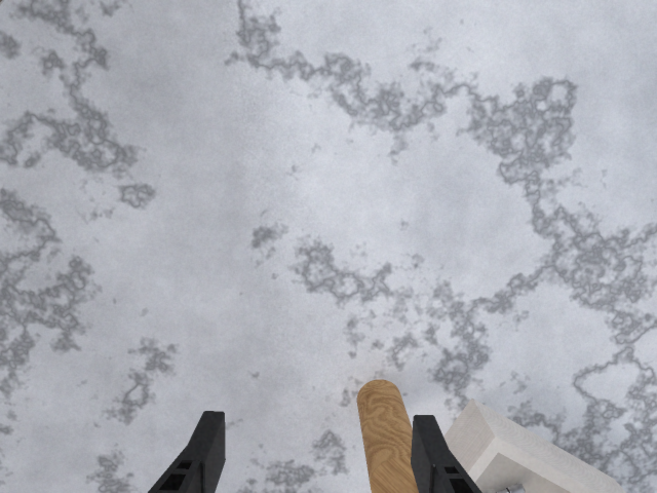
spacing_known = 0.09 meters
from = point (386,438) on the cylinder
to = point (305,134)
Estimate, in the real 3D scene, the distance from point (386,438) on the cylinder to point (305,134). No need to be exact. 0.09 meters
